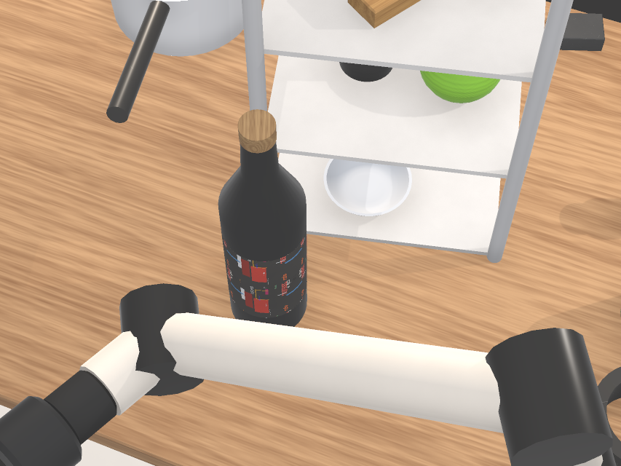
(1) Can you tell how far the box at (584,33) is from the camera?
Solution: 134.5 centimeters
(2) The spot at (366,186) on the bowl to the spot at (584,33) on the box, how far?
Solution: 31.4 centimeters
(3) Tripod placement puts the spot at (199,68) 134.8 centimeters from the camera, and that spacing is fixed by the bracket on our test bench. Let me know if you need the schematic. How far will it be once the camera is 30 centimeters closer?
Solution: 104.8 centimeters
